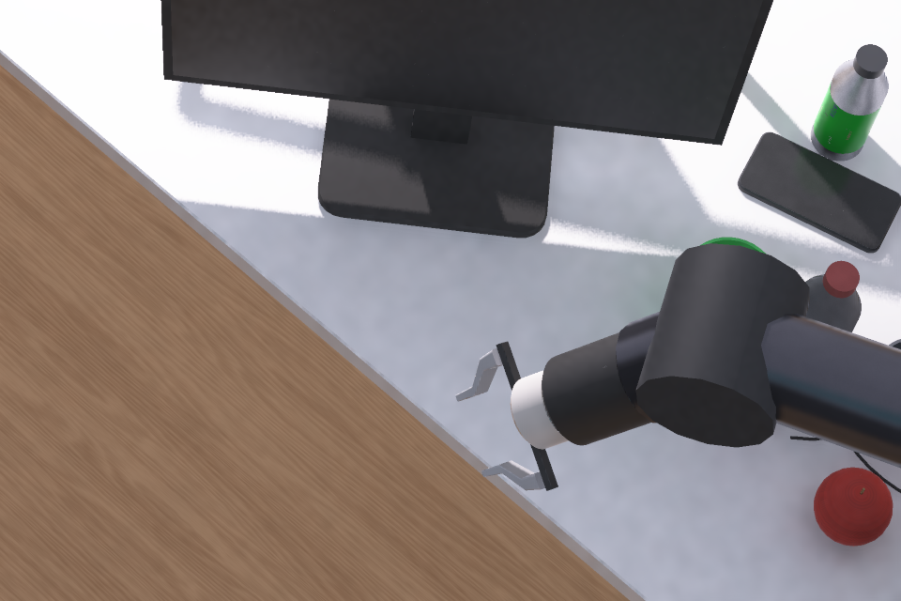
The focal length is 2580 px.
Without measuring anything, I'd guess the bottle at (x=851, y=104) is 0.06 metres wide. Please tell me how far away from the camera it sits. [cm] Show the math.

Actual size: about 5.2 cm
Edges: (827, 91), (878, 113)
Size in pixels = sqrt((878 - 827)^2 + (113 - 91)^2) = 56 px
Depth = focal length * actual size / size in pixels = 2580 * 5.2 / 56 = 239.6 cm
